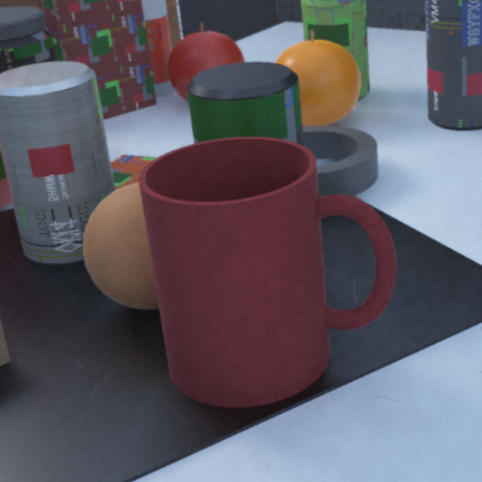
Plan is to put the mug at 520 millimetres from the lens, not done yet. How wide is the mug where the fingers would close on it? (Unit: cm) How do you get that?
Depth ≈ 41.0 cm
Endpoints: (156, 285), (394, 247)
Size in pixels = √((394 − 156)² + (285 − 247)²) = 241 px
Focal length ≈ 870 px
Actual size = depth × size in pixels / focal length = 41.0 × 241 / 870 = 11.4 cm
